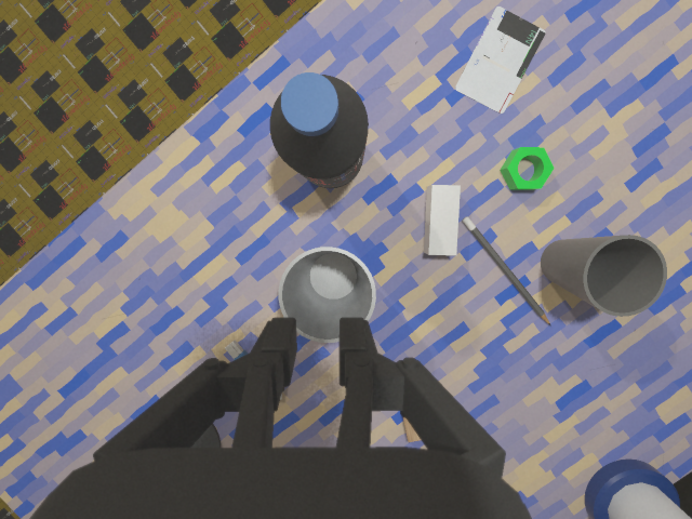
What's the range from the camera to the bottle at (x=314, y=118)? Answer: The scene depth at the bottle at (x=314, y=118) is 0.21 metres.
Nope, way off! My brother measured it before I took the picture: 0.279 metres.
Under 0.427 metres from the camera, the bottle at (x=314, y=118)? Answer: yes
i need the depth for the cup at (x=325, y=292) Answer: The distance between the lens and the cup at (x=325, y=292) is 0.549 metres.
